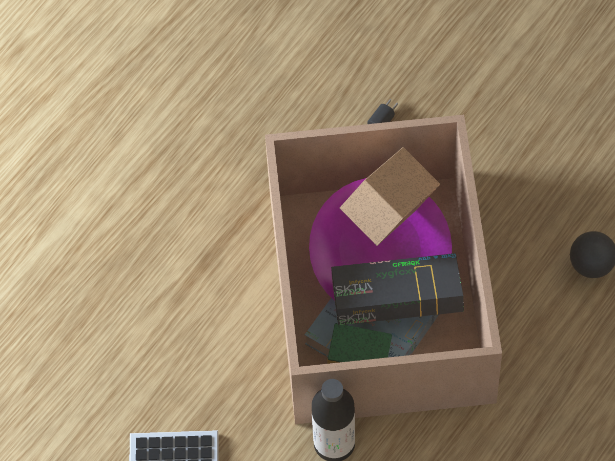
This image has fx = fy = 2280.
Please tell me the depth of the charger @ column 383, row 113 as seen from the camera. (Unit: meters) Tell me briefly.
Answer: Roughly 3.59 m from the viewpoint.
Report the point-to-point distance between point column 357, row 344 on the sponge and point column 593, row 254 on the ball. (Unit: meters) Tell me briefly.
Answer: My estimate is 0.38 m.
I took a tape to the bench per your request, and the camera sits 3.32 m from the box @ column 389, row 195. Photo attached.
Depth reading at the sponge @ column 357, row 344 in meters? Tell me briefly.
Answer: Depth: 3.34 m.
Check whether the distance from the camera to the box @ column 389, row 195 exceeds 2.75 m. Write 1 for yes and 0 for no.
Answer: 1
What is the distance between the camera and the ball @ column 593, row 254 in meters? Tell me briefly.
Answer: 3.41 m.
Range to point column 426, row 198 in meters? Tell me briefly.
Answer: That's 3.4 m.
